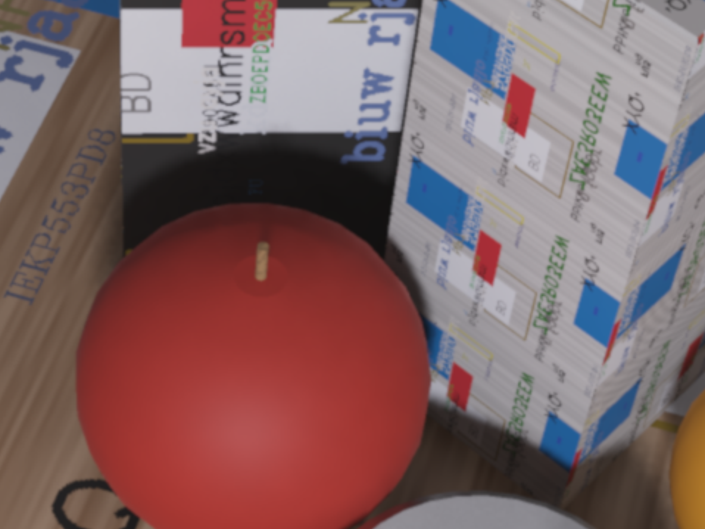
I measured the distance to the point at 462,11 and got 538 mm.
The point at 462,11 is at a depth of 538 mm.
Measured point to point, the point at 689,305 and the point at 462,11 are 137 mm apart.
